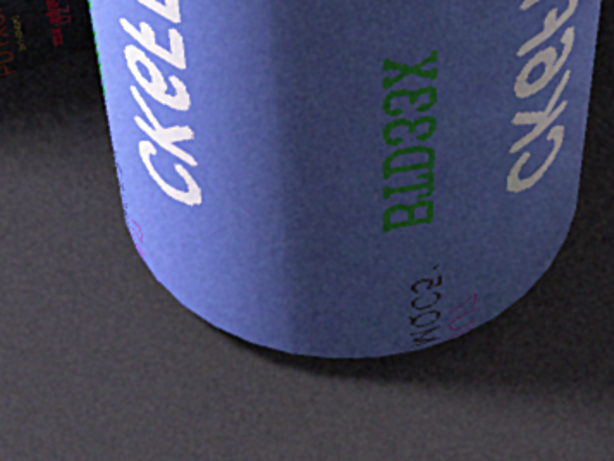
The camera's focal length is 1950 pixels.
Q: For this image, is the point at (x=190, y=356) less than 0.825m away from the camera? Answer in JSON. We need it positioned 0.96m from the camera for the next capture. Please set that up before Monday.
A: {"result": true}
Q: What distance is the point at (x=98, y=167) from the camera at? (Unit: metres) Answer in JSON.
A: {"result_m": 0.358}
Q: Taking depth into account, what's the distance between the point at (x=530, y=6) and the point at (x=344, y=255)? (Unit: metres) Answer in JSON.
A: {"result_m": 0.053}
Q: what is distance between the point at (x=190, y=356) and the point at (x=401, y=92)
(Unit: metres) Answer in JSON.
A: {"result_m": 0.079}
